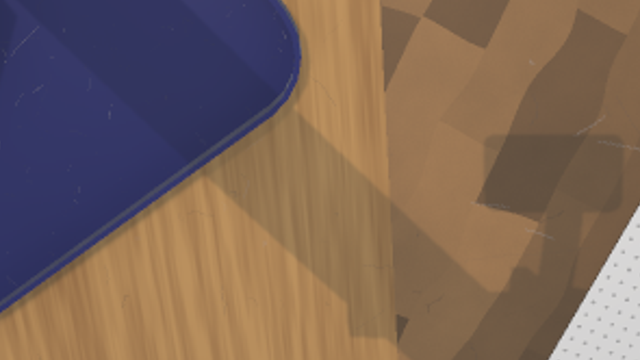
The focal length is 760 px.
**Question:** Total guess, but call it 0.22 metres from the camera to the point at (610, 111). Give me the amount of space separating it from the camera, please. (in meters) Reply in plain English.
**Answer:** That's 0.346 metres.

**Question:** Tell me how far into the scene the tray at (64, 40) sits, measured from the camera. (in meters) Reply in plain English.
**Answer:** 0.329 metres or so.

